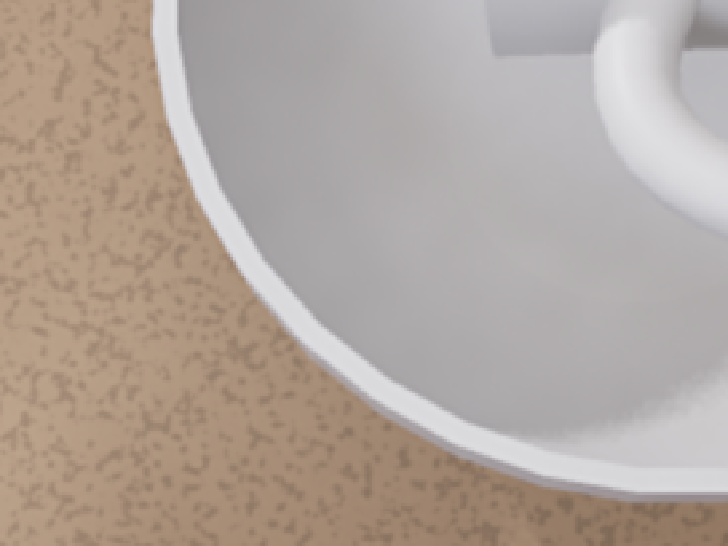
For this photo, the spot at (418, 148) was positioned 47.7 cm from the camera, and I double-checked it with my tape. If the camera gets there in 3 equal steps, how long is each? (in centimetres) 15.9 cm
